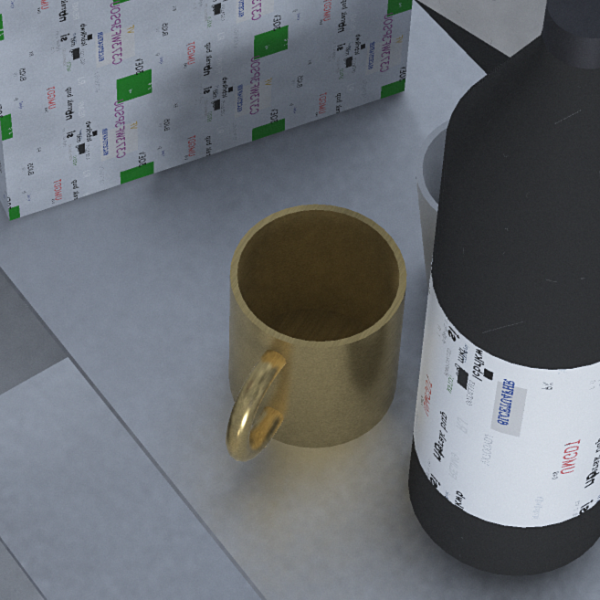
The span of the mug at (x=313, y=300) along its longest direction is 10.6 centimeters.
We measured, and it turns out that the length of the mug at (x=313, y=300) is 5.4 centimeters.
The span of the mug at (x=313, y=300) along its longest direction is 5.4 centimeters.
